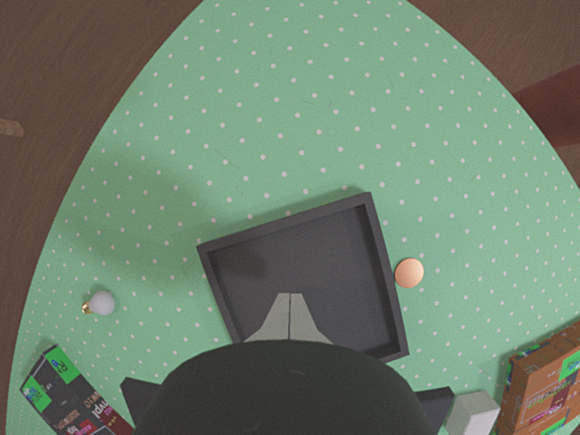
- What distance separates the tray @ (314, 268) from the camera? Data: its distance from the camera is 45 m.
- It looks closer to 0.205 m, so I'd double-check that 45 m.
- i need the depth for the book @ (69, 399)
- 0.211 m.
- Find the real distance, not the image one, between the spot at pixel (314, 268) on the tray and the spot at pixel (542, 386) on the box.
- 0.256 m.
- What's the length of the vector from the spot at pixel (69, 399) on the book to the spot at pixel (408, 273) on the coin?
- 0.361 m.
